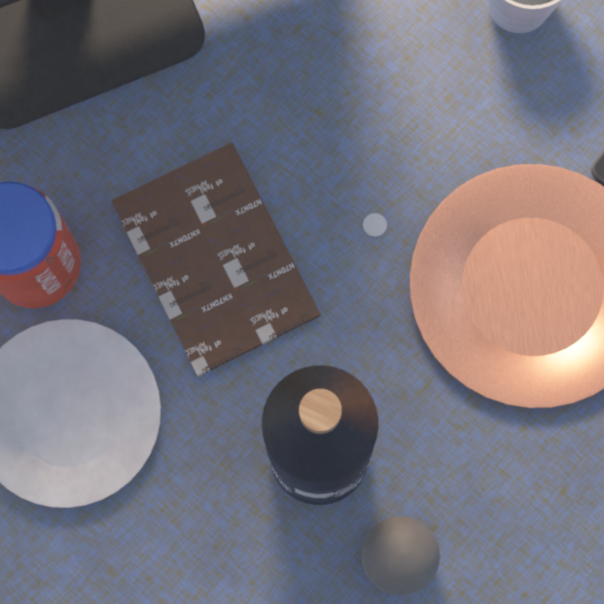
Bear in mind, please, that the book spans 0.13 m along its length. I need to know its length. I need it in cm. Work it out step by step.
Actual size = 13.0 cm (given)
There's nothing to calculate: the length is 13.0 cm.
